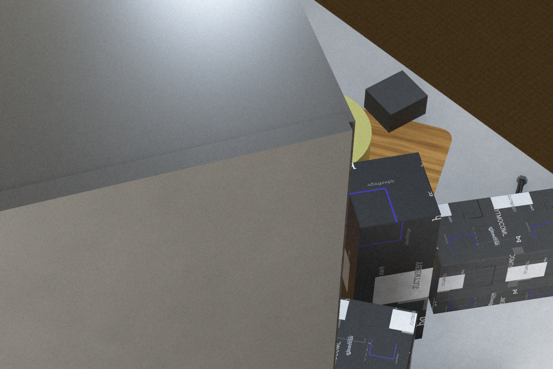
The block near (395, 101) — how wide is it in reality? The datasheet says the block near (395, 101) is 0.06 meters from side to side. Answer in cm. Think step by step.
True size ≈ 6.0 cm (as stated)
No estimate is needed, so the answer is 6.0 cm.
